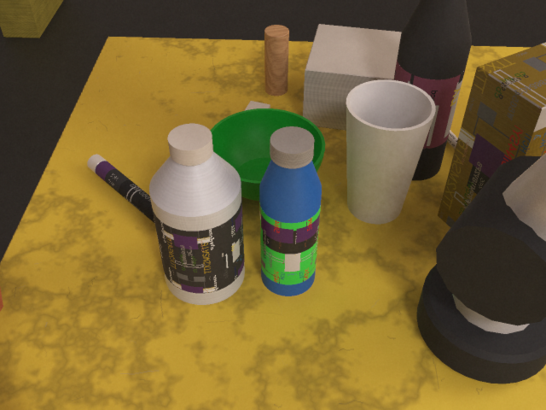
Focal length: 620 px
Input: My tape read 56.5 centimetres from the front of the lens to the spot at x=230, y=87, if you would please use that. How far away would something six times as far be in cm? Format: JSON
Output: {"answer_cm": 339}
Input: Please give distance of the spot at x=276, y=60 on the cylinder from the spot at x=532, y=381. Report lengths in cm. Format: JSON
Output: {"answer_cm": 32.1}
